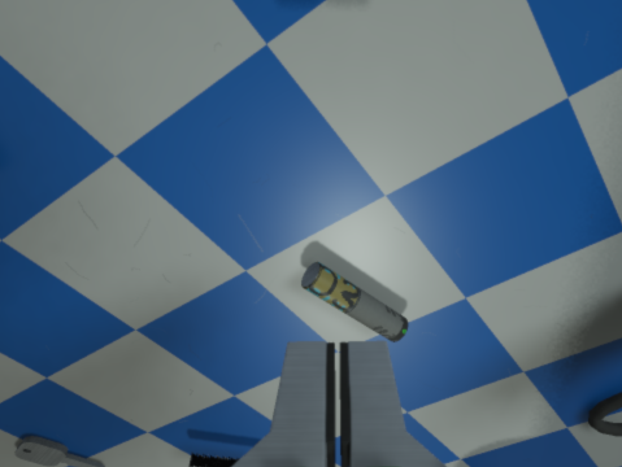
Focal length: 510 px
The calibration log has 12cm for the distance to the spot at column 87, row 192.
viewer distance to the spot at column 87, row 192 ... 12cm
